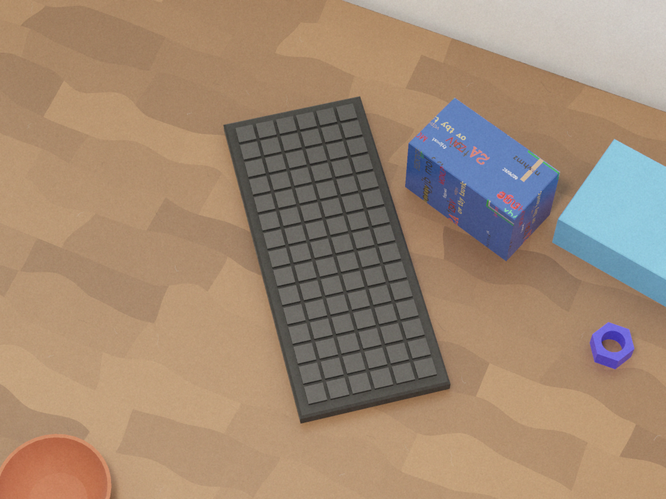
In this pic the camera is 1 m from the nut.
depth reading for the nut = 1 m
